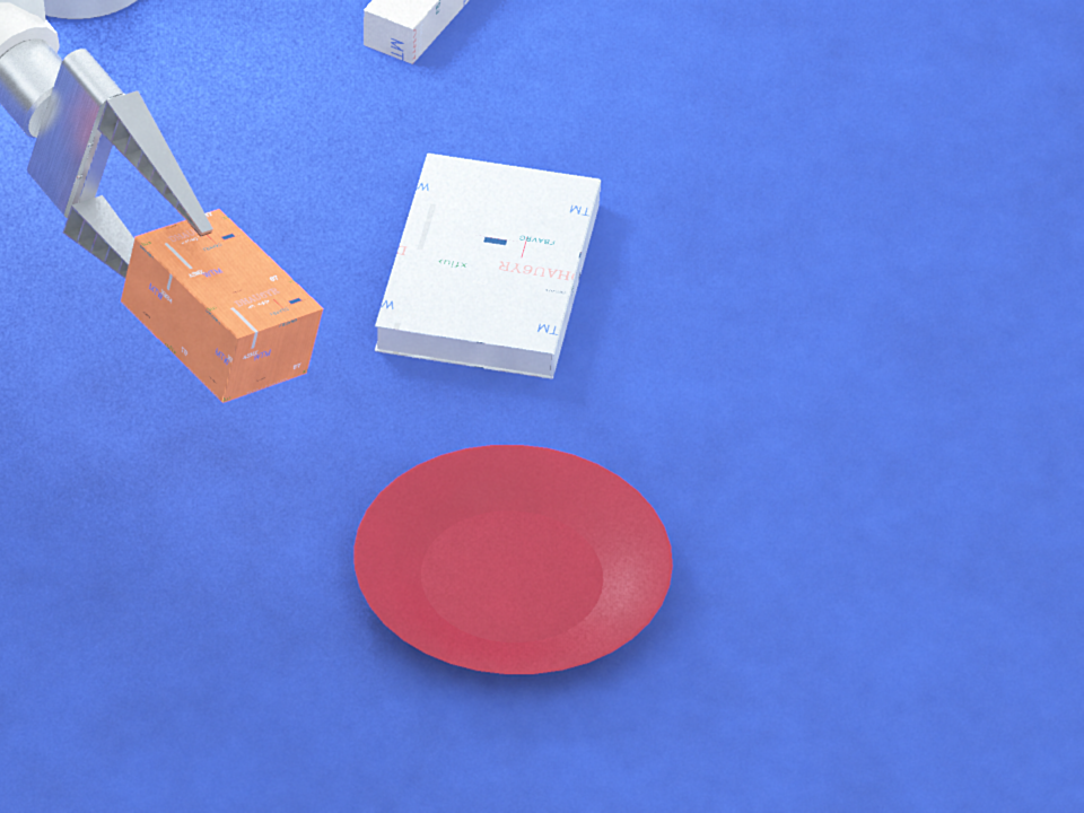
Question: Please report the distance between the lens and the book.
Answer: Around 4.1 metres.

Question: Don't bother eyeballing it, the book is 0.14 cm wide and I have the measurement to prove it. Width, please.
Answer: That 0.14 cm doesn't fit this picture. I'd estimate 0.14 metres.

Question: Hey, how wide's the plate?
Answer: Around 0.23 metres.

